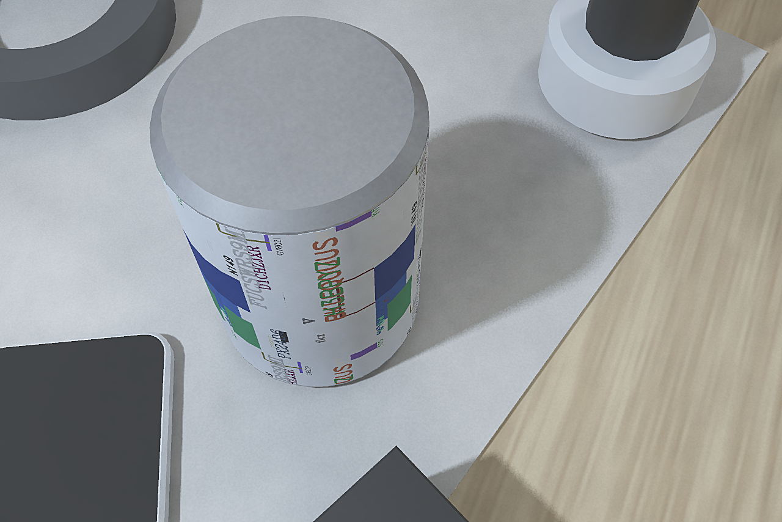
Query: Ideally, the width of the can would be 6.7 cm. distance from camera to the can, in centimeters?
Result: Roughly 19.3 cm.
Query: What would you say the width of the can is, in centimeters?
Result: Roughly 7.2 cm.
